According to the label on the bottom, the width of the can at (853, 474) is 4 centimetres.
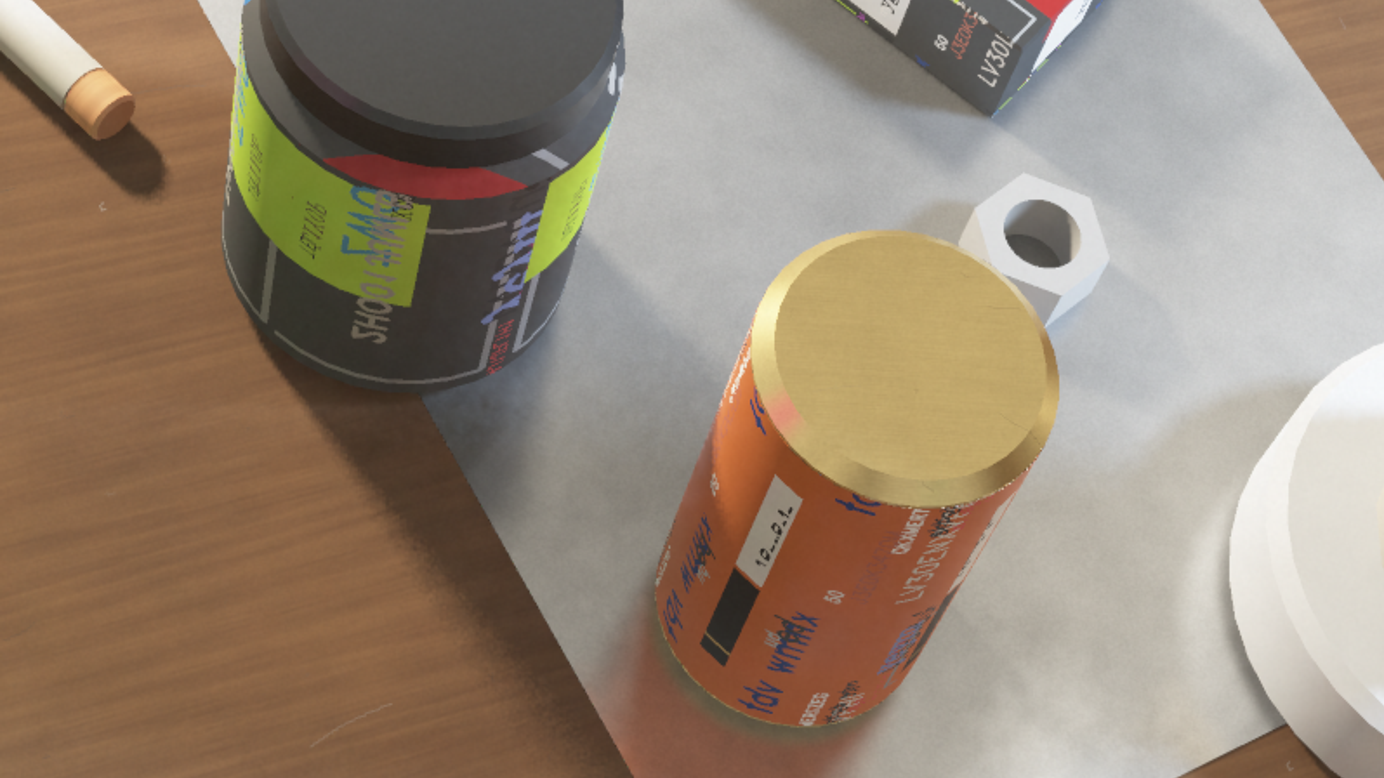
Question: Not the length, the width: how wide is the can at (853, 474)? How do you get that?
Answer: Real size = 4.0 cm (given)
Answer: 4.0 cm
